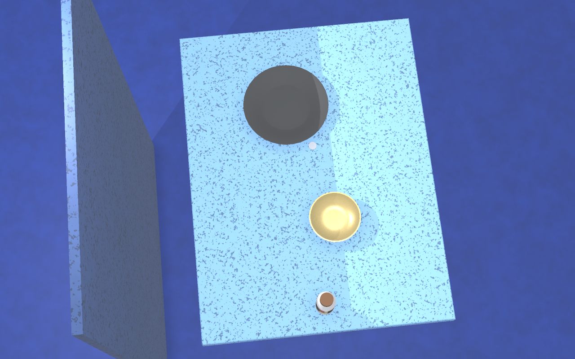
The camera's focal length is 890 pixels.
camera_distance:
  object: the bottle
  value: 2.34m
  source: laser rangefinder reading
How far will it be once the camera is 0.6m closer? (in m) 1.74m
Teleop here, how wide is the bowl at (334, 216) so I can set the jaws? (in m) 0.14m
